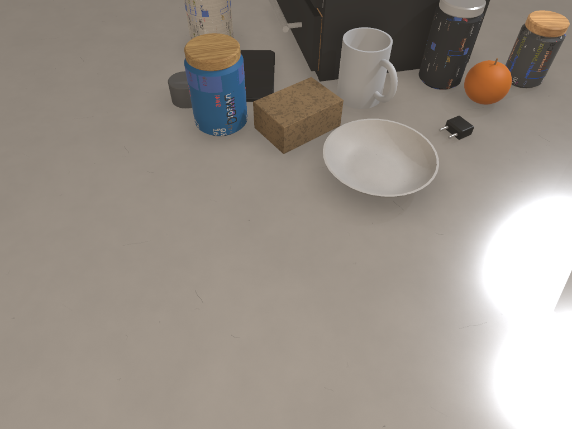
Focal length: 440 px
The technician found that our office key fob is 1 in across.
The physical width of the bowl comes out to 6 in.
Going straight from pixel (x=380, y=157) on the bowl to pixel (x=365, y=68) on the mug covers 5 in.
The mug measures 3 in across.
